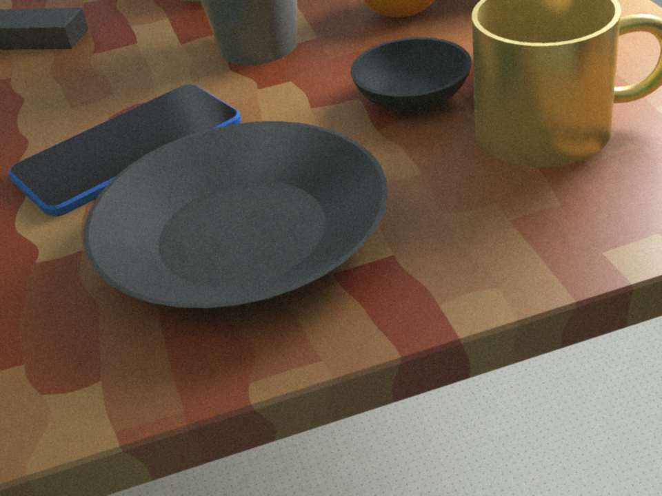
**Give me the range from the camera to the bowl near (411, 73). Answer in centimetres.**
64.7

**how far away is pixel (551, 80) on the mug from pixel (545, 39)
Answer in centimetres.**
8.2

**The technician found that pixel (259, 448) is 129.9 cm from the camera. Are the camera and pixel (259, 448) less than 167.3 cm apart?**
Yes.

